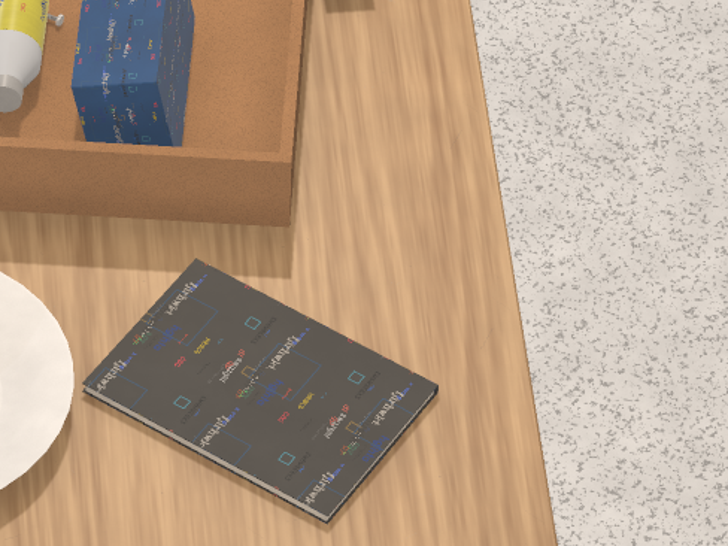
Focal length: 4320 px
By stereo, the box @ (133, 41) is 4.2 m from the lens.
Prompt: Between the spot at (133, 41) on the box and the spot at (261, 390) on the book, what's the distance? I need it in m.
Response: A straight line from the spot at (133, 41) on the box to the spot at (261, 390) on the book would be 0.4 m long.

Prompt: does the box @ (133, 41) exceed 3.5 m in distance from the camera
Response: yes

